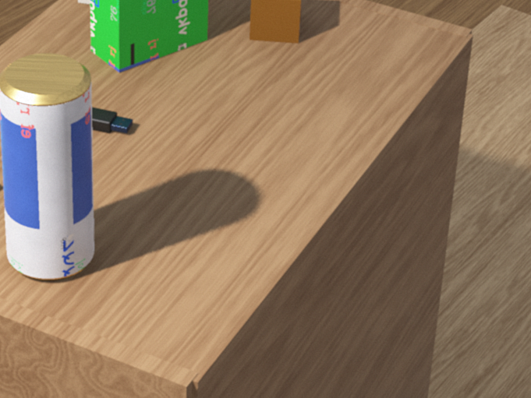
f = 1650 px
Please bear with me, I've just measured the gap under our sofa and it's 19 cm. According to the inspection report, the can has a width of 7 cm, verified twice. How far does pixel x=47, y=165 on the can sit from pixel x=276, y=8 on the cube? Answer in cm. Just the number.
44
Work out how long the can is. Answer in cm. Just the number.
19
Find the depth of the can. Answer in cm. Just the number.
128
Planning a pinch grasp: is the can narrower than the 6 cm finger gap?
Nope
